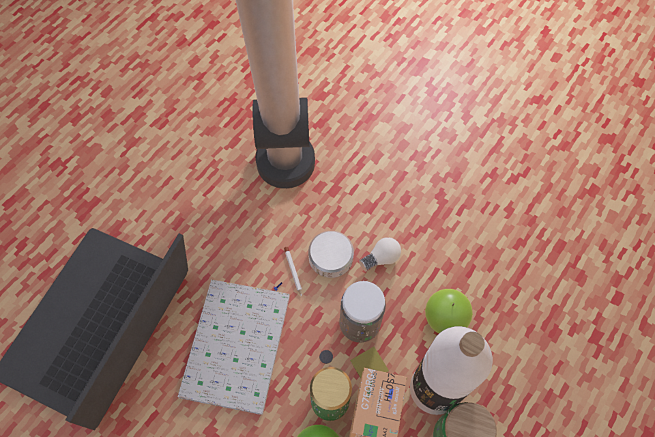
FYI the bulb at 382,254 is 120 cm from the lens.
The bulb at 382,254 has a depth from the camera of 120 cm.
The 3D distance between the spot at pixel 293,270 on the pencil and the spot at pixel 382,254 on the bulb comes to 17.5 cm.
